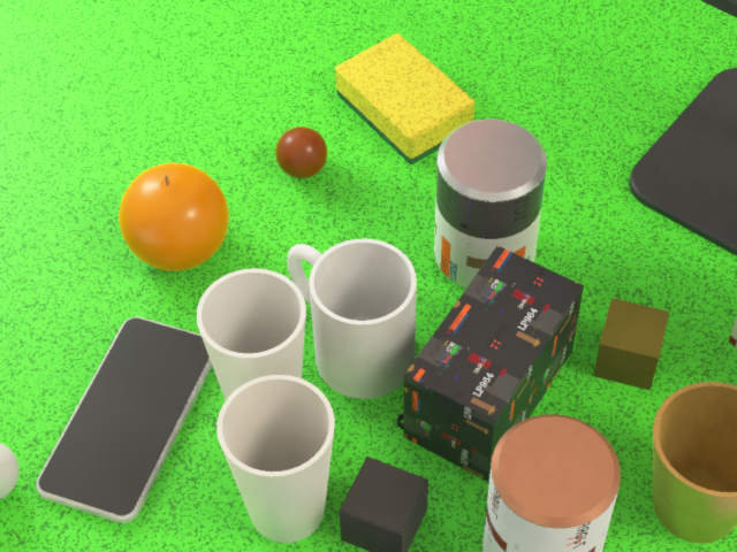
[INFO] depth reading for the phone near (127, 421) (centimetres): 95
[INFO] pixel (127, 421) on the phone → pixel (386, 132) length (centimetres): 31.1
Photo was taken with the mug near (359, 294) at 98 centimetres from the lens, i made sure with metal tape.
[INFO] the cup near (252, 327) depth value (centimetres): 93
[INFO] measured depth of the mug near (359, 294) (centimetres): 98
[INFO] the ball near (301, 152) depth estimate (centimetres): 105.4
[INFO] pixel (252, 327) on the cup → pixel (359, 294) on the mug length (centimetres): 8.9
